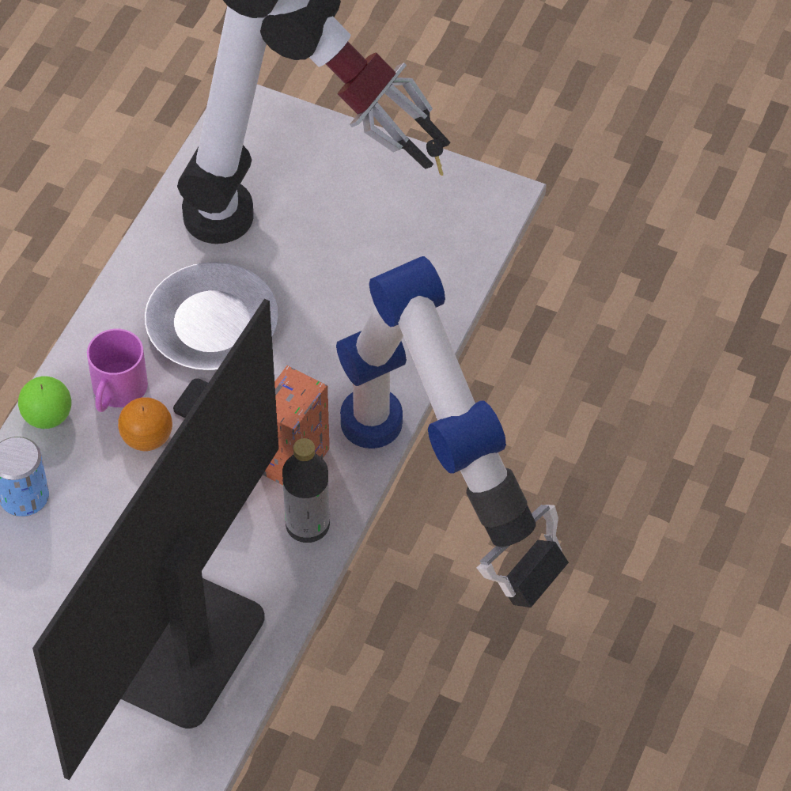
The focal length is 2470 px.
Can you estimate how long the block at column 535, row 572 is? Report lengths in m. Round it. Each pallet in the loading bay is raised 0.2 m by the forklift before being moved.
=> 0.1 m
